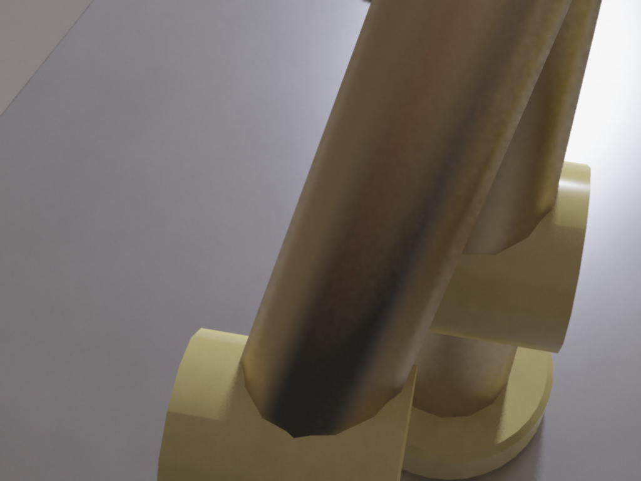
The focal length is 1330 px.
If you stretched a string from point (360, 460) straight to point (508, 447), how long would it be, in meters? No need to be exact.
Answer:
0.21
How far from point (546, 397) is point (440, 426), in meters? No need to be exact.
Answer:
0.06
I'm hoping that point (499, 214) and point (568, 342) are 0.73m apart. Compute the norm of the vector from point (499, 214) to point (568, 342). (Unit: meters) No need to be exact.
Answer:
0.25
